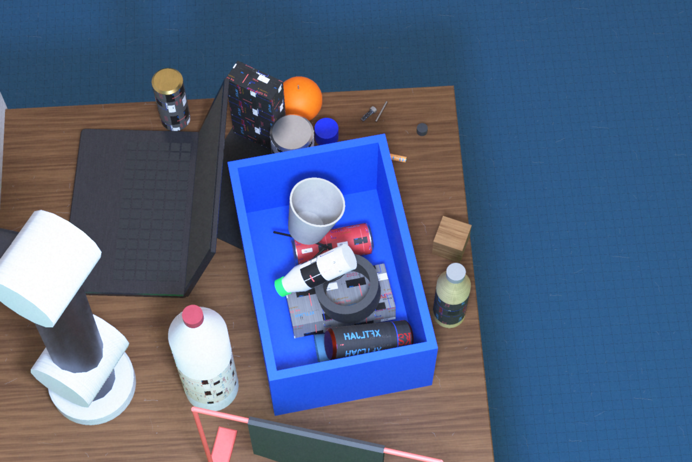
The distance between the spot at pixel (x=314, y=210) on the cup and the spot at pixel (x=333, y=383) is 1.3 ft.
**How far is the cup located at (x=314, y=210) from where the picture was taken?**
Approx. 9.9 ft

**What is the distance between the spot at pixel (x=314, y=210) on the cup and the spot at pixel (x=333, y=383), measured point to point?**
1.3 ft

